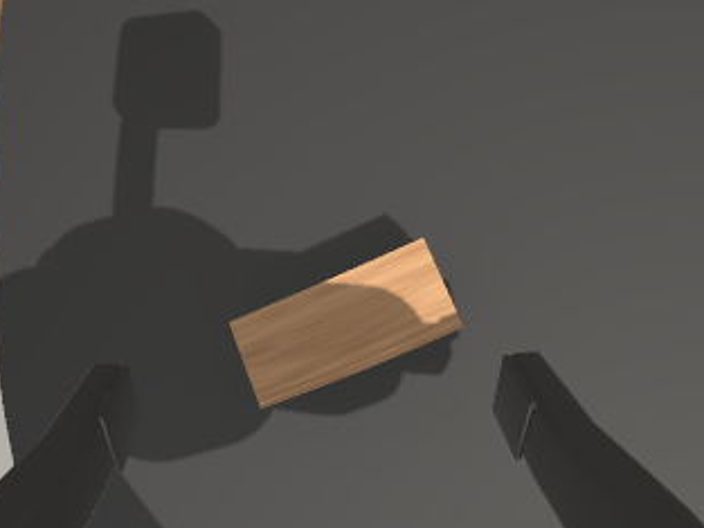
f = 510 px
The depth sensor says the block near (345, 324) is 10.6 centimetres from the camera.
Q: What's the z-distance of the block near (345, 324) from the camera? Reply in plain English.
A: The camera sees the block near (345, 324) at a depth of 10.6 centimetres.
